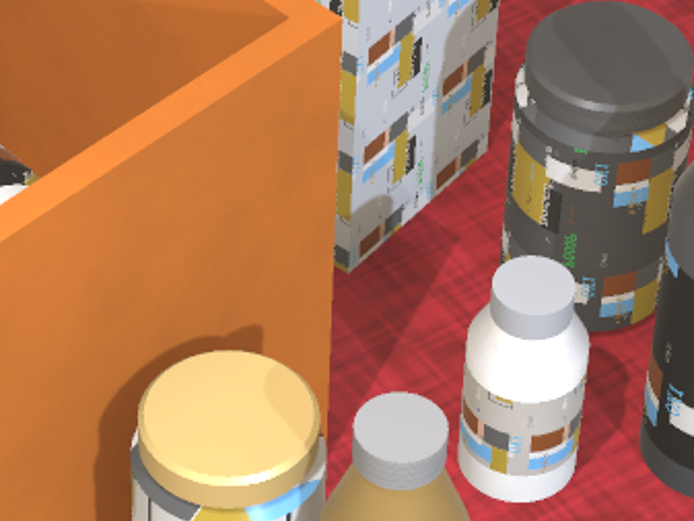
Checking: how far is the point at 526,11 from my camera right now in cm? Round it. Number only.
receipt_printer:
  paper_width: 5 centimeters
139
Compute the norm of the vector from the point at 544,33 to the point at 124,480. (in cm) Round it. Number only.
24
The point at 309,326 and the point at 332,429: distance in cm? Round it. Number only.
9
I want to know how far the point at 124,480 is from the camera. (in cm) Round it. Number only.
110
